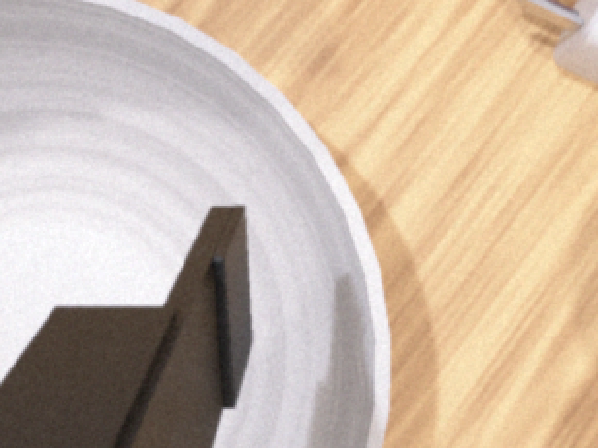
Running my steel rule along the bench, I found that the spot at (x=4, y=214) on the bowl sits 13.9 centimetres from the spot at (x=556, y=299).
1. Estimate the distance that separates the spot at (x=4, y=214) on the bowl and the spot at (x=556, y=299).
13.9 centimetres
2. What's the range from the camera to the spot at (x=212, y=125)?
19.3 centimetres
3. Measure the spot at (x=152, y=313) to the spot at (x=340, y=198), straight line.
8.1 centimetres
